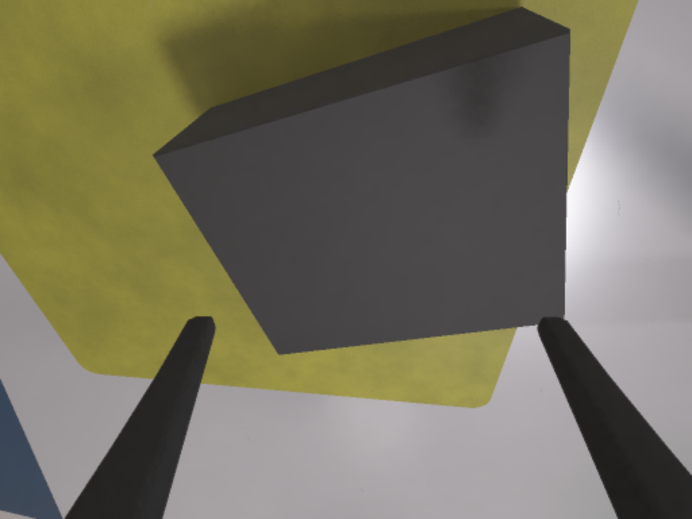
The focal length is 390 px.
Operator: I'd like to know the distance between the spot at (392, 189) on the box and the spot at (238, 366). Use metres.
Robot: Looks like 0.257 metres.
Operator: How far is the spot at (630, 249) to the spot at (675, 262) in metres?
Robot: roughly 0.029 metres
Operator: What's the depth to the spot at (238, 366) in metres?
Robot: It's about 0.348 metres away.
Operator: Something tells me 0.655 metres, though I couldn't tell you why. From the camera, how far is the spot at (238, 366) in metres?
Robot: The spot at (238, 366) sits about 0.348 metres away.
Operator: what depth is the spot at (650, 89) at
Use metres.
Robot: Maybe 0.178 metres.
